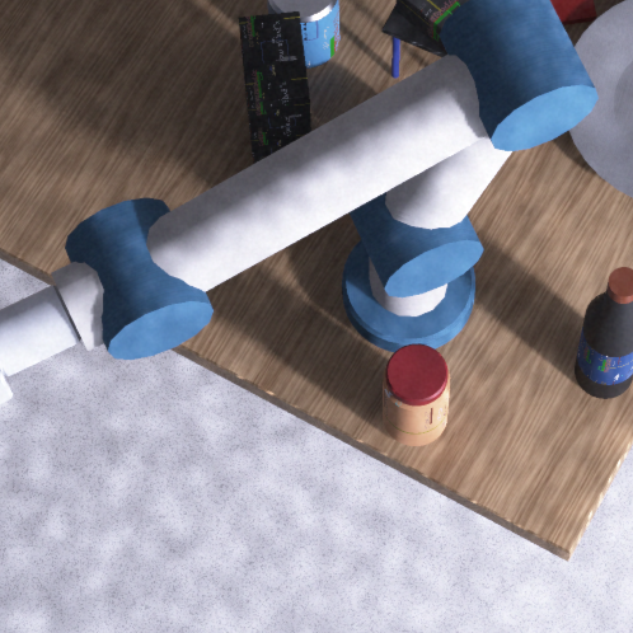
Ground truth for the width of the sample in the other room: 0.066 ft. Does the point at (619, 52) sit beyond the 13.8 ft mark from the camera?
No.
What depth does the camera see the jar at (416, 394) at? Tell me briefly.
Around 8.2 ft.
